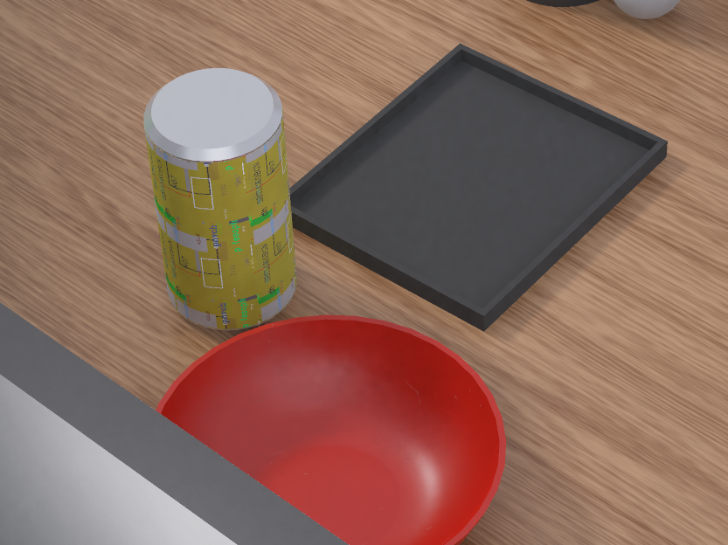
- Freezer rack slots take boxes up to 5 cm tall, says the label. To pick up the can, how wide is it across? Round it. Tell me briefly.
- roughly 6 cm
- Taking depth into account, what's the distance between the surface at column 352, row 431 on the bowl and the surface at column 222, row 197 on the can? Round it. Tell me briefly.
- About 13 cm apart.
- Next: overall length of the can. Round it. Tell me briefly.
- It's about 13 cm long.
